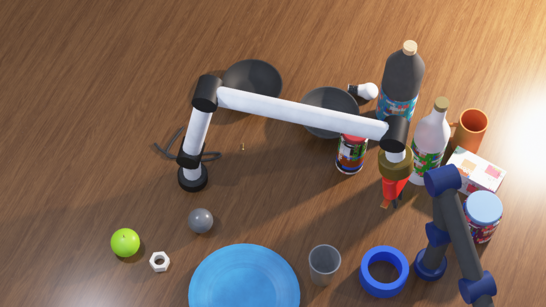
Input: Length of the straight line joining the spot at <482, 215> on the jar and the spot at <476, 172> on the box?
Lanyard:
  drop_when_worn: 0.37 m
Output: 0.13 m
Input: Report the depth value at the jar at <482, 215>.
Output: 2.26 m
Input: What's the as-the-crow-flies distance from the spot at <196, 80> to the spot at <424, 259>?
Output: 0.72 m
